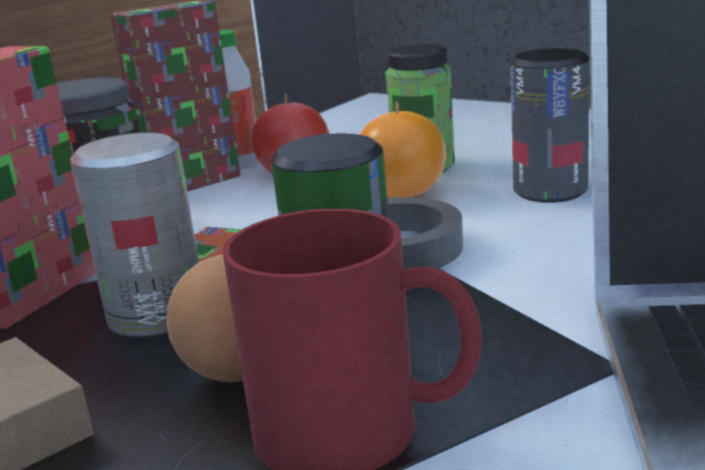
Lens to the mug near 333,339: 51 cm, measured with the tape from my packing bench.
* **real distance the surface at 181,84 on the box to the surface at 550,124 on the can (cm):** 46
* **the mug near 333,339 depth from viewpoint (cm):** 51
